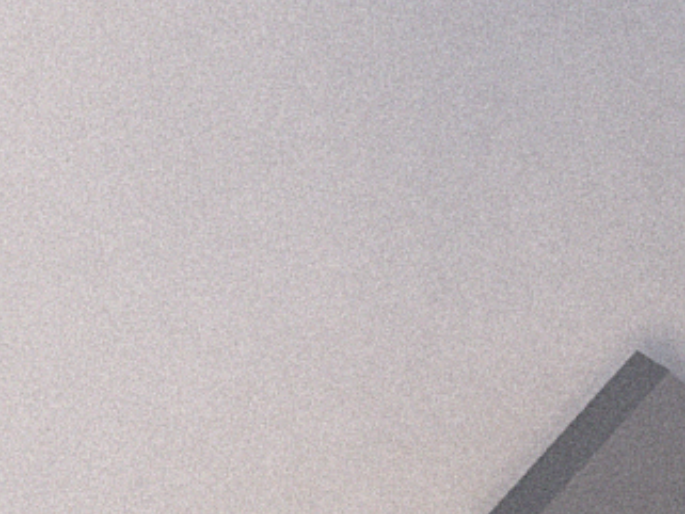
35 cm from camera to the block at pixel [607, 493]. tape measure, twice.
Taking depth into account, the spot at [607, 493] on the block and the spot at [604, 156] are 9.4 cm apart.
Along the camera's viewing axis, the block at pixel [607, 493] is 35 cm out.
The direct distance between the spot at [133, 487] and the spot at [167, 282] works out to 6 cm.
